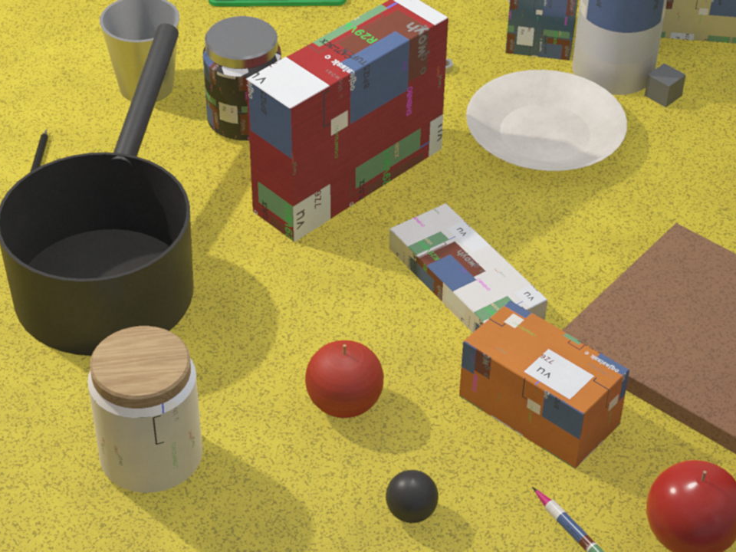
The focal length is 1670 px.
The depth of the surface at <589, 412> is 1.35 m.
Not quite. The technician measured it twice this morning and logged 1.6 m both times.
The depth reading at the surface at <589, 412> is 1.6 m.
